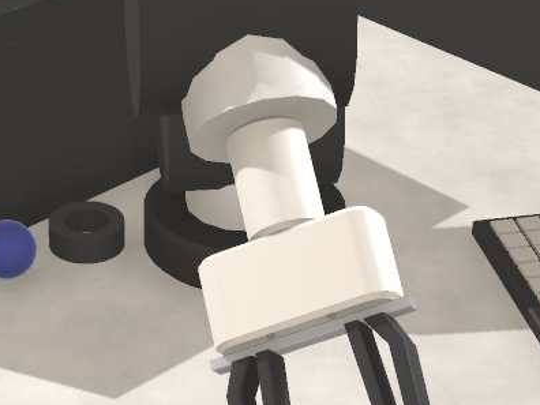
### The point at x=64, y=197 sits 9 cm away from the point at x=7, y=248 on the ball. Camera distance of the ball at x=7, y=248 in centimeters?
115 cm.

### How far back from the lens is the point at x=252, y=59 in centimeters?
90 cm.

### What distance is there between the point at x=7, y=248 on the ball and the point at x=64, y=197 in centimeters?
9 cm.

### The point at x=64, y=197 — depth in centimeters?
123 cm.

